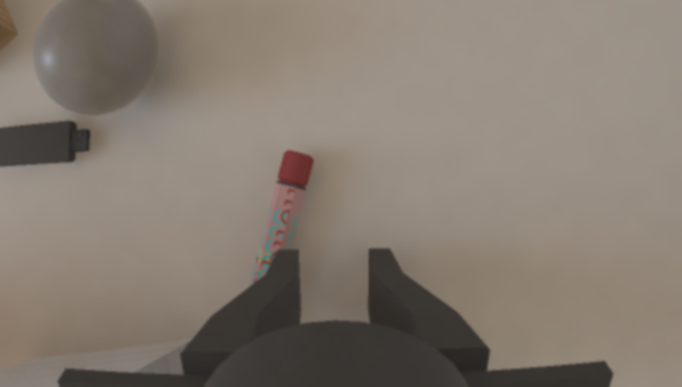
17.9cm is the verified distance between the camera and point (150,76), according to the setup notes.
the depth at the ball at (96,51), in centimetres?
15.7

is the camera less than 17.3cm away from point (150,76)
nope

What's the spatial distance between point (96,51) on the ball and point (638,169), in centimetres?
18.2

